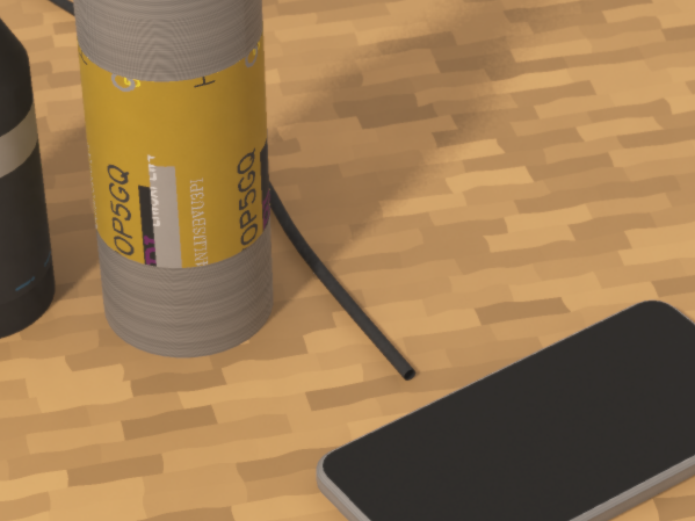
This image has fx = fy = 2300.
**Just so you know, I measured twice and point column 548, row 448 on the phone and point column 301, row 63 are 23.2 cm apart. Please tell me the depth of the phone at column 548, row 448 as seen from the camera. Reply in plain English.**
69.7 cm from the camera.

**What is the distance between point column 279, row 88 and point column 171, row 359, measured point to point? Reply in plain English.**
I get 15.5 cm.

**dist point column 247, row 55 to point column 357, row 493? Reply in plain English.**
Straight line: 13.4 cm.

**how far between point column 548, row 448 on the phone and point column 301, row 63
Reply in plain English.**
Based on your figure, 23.2 cm.

